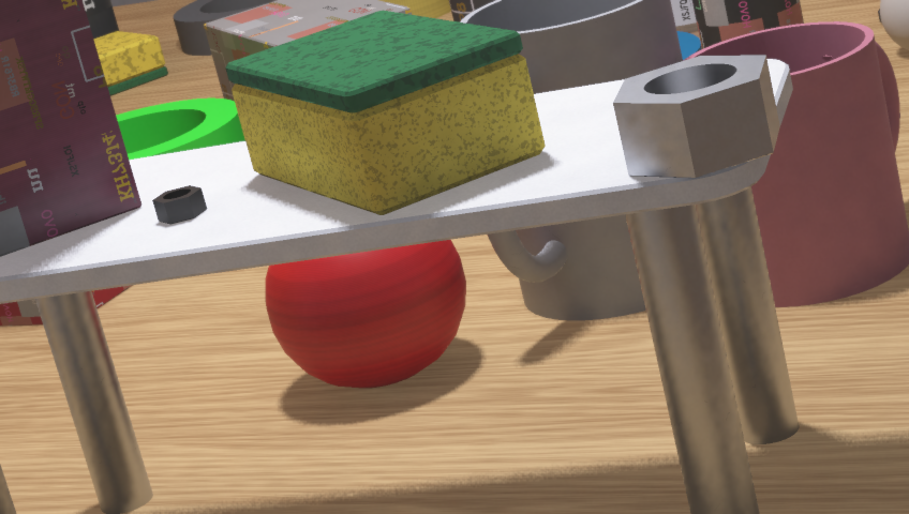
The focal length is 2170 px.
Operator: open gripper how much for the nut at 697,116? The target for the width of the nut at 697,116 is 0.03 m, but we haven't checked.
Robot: 0.041 m
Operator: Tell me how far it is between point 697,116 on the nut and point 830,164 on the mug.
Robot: About 0.224 m.
